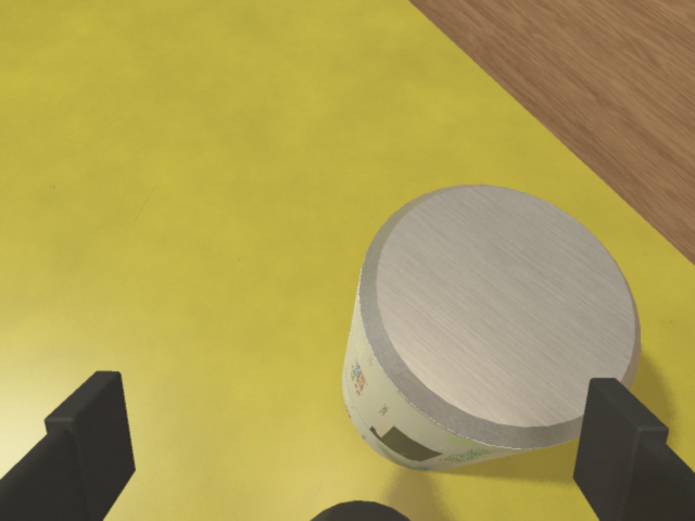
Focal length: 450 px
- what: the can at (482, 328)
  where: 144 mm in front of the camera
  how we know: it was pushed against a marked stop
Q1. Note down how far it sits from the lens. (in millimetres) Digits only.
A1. 144

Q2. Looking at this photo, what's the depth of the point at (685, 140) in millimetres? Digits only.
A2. 636

